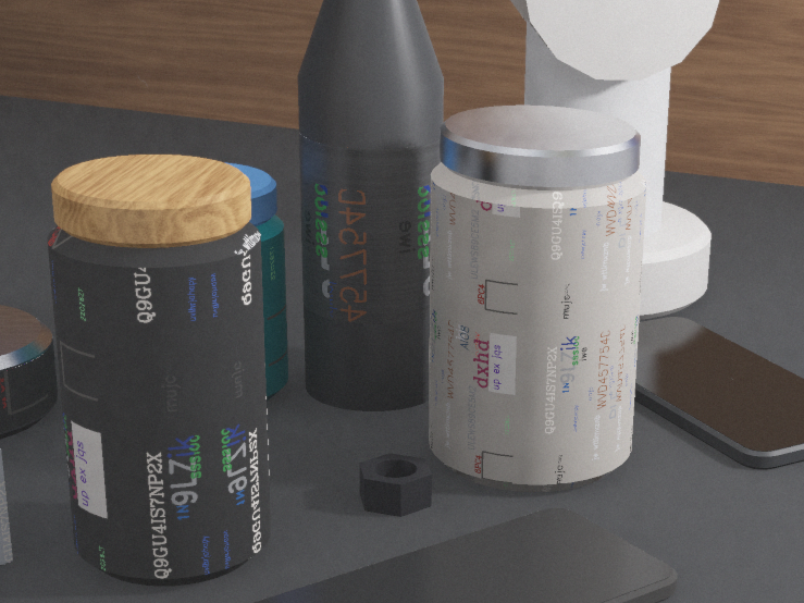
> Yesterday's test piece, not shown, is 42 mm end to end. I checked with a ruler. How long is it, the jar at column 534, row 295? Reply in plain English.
The true length of the jar at column 534, row 295, not its pixel size, is 152 mm.
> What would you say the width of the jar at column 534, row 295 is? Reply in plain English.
In reality, the jar at column 534, row 295 is 80 mm wide.
